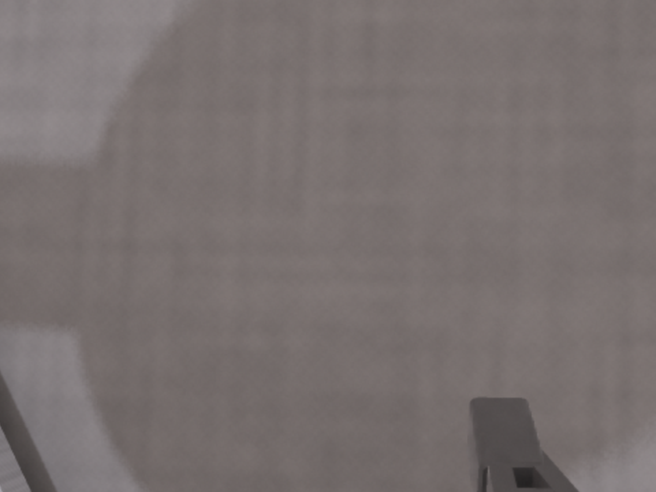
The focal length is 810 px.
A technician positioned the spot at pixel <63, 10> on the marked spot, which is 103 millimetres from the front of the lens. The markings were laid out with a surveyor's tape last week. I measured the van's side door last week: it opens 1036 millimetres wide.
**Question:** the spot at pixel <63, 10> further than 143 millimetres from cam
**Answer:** no

